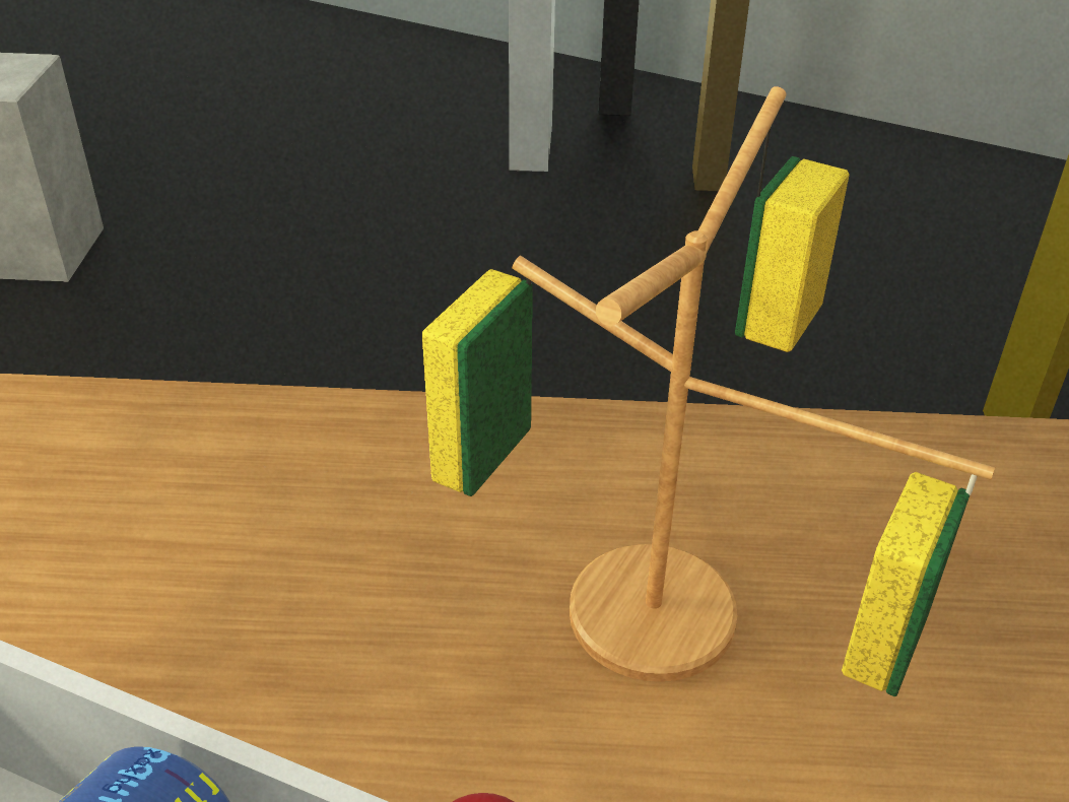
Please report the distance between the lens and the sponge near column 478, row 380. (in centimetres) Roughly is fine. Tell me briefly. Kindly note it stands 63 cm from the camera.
63 cm, going by the figure you gave.
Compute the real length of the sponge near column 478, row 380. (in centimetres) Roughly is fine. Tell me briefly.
12 cm end to end.
